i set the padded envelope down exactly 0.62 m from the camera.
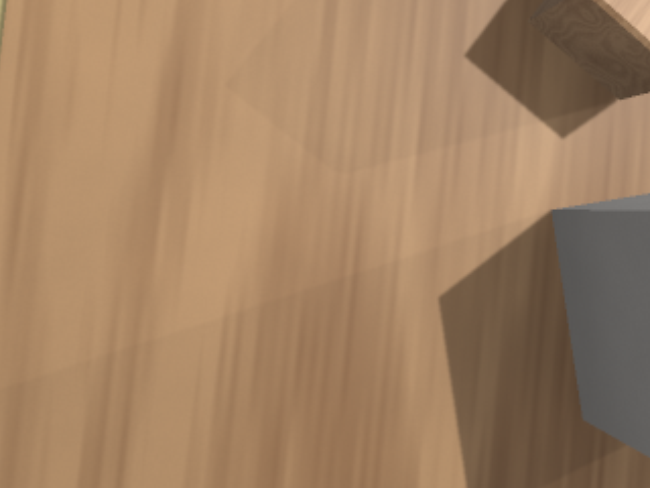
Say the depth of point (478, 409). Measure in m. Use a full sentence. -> Measured from the camera, point (478, 409) is 0.203 m away.
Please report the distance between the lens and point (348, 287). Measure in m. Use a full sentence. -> Point (348, 287) is at a depth of 0.197 m.
